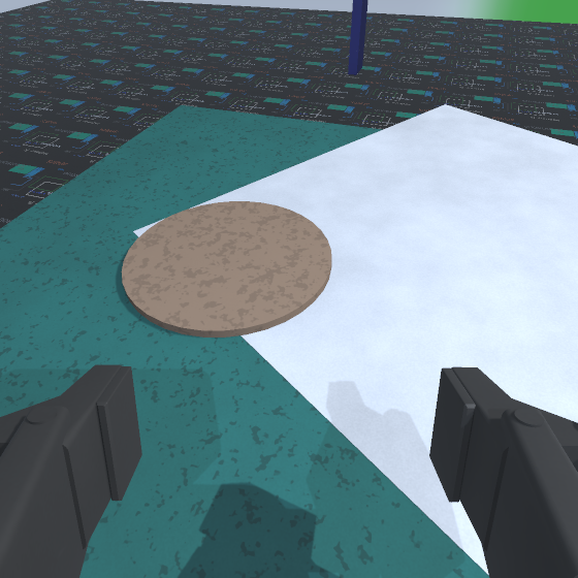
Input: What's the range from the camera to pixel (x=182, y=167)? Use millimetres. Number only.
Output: 300
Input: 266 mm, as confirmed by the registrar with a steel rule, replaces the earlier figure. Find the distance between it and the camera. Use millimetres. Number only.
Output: 266
